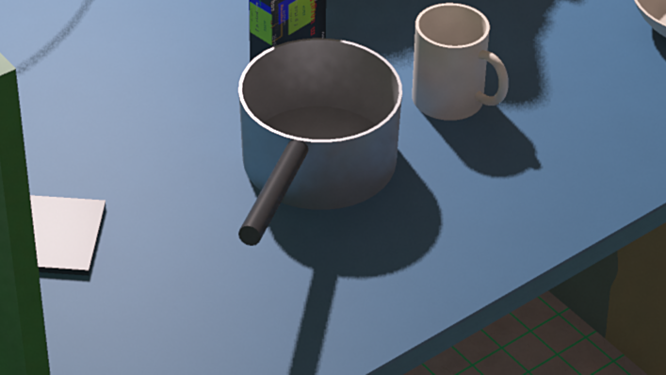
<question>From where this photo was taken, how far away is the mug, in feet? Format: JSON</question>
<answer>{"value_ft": 6.3}</answer>
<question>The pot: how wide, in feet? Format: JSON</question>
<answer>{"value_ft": 0.5}</answer>
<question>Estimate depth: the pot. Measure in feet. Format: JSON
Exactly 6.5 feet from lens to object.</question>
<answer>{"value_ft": 6.5}</answer>
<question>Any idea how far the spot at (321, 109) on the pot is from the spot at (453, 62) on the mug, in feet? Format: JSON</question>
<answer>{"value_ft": 0.5}</answer>
